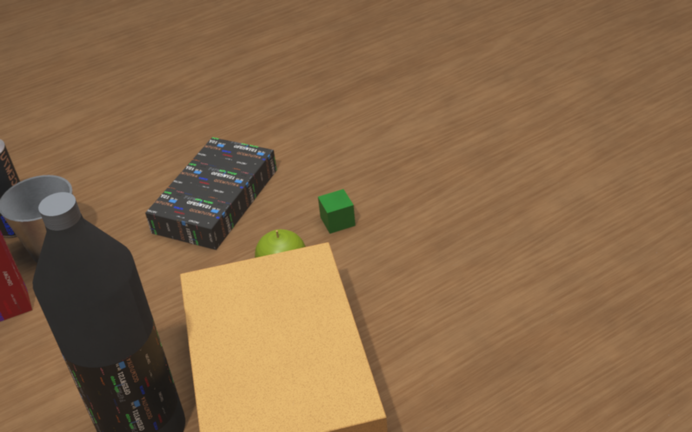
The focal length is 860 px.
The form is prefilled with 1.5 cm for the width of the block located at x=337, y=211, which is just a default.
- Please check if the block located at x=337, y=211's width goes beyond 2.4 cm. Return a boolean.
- true
